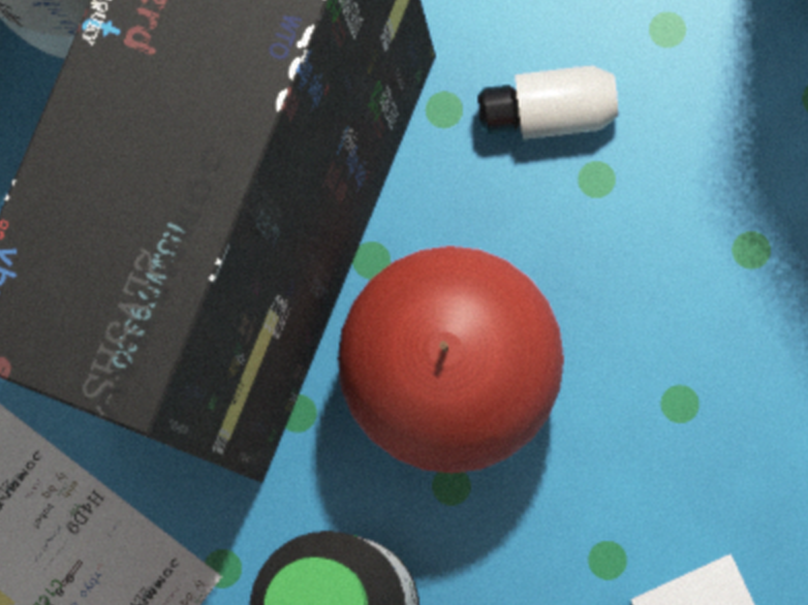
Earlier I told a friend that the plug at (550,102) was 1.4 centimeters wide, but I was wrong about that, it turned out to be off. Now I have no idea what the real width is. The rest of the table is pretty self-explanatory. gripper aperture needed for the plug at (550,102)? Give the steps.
Depth ~ 85.3 cm
Opposite edges: (544, 71), (551, 134)
Apparent size = sqrt((551 - 544)**2 + (134 - 71)**2) = 63 px
Focal length ~ 2480 px
True size = depth * apparent size / focal length = 85.3 * 63 / 2480 = 2.2 cm
